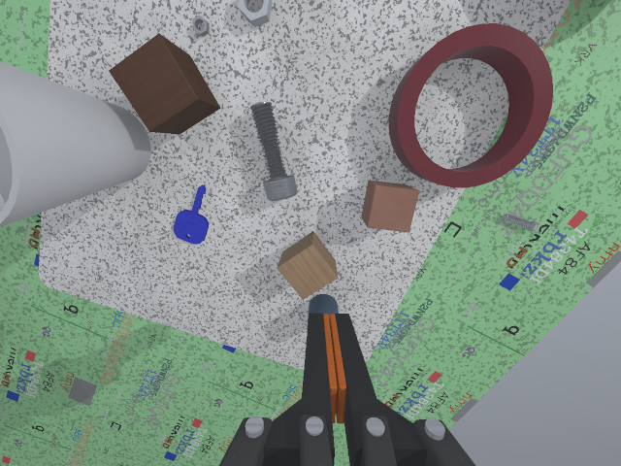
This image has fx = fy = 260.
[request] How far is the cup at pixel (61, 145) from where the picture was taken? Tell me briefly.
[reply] 12.8 cm, roughly.
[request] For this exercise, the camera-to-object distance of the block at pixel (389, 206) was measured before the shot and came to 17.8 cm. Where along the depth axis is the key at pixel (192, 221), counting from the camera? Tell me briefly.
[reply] 21.4 cm.
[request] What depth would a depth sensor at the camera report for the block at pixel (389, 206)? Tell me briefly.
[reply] 17.8 cm.
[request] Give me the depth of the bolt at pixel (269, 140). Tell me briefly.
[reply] That's 17.9 cm.
